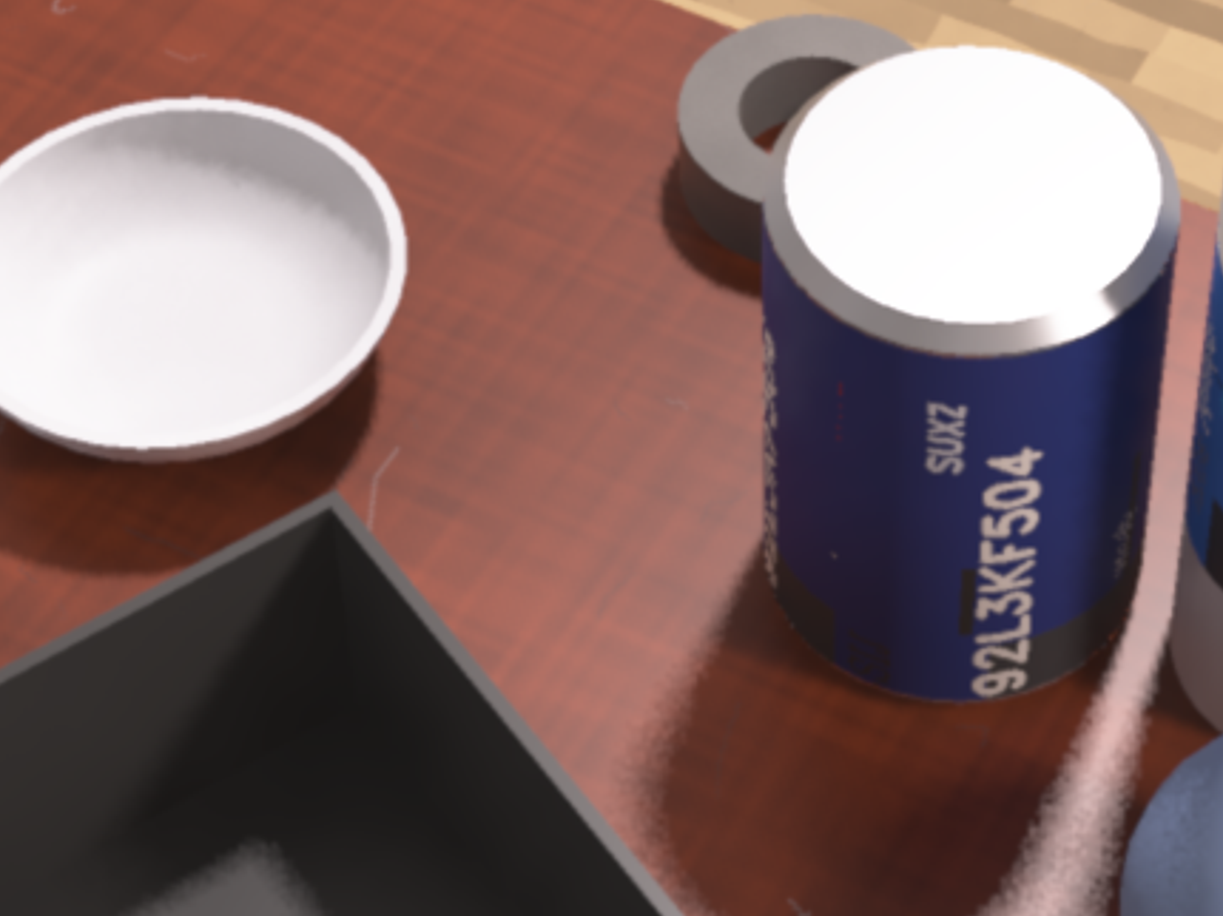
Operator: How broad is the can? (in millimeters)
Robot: 72 mm
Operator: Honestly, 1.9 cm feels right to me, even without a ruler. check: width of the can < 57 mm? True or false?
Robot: false
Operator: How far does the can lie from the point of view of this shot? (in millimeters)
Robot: 682 mm
